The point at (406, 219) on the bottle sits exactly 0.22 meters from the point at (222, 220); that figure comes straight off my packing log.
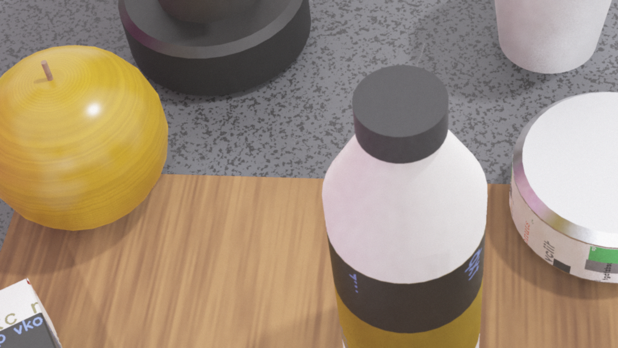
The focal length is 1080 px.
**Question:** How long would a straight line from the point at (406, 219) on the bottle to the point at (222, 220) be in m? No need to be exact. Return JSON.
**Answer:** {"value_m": 0.22}

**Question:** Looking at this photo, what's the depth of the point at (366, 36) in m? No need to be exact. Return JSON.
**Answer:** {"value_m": 0.74}

